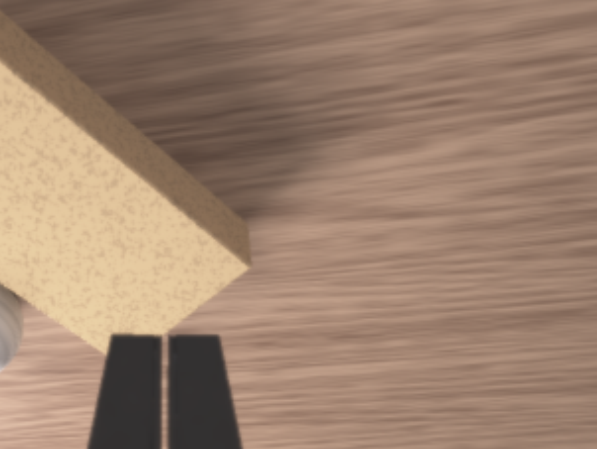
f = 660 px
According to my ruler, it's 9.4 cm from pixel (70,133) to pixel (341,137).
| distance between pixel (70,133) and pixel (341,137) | 9.4 cm. |
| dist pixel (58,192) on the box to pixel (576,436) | 26.9 cm. |
